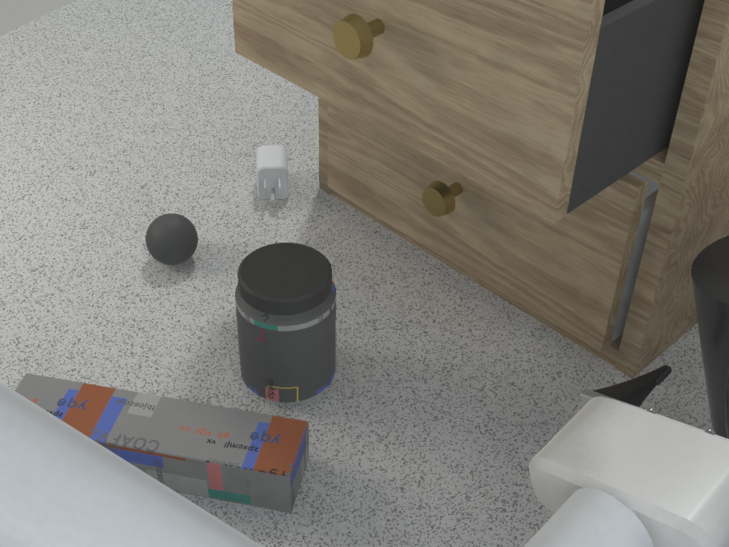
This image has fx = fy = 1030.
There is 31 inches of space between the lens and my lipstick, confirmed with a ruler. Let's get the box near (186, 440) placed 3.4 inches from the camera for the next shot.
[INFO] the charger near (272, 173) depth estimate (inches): 35.9
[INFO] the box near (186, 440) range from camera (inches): 25.9
